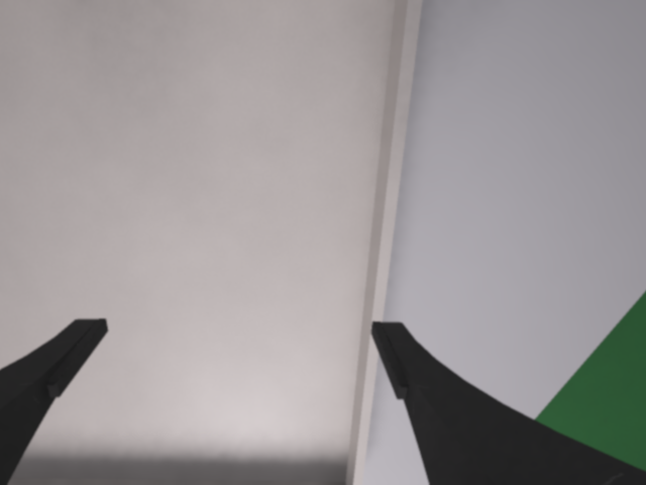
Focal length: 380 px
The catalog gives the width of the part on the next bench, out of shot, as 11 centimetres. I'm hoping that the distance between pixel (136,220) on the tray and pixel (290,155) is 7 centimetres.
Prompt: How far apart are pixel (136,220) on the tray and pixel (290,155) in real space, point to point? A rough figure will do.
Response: roughly 6 centimetres

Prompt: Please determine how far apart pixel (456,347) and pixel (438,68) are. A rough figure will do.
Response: roughly 11 centimetres

